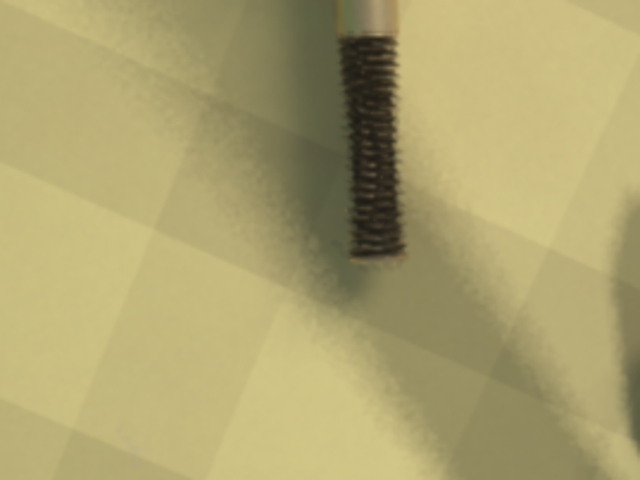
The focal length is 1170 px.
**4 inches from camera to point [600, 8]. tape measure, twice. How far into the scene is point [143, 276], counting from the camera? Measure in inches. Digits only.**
4.2

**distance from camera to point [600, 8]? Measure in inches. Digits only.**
4

